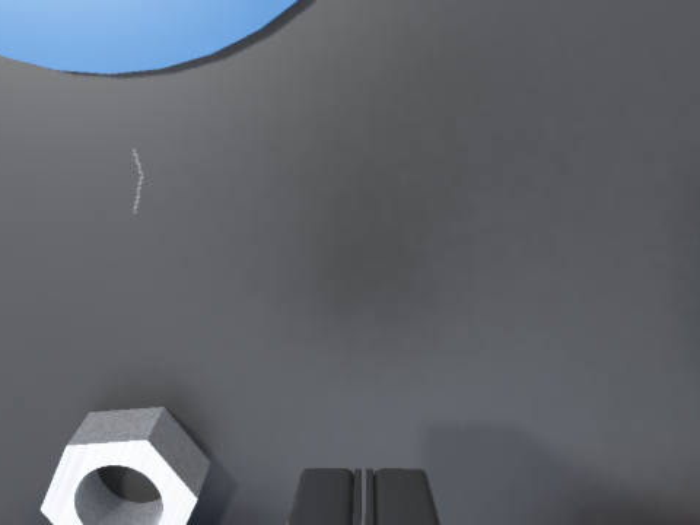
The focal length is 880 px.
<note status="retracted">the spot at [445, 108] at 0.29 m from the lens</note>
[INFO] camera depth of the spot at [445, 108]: 0.155 m
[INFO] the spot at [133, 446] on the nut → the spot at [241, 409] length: 0.022 m
